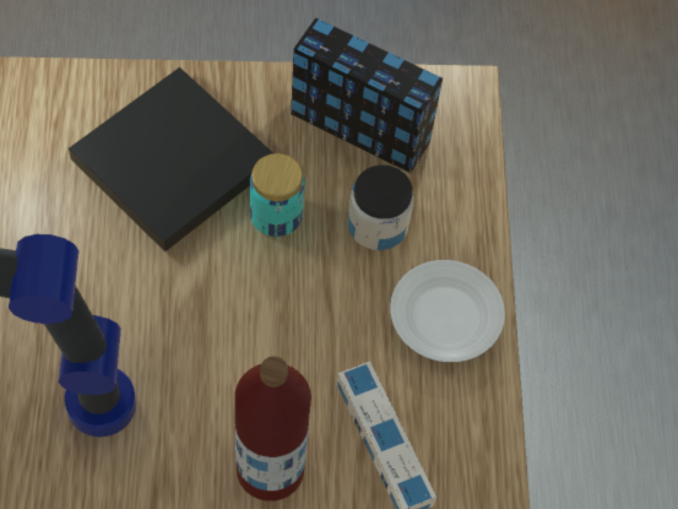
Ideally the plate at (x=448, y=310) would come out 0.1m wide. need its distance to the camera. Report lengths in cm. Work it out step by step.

True size ≈ 15.3 cm
Edges: (391, 310), (504, 310)
Size in pixels = 504 - 391 = 113 px
Focal length ≈ 1450 px
Distance = focal length × true size / size in pixels = 1450 × 15.3 / 113 = 196.3 cm
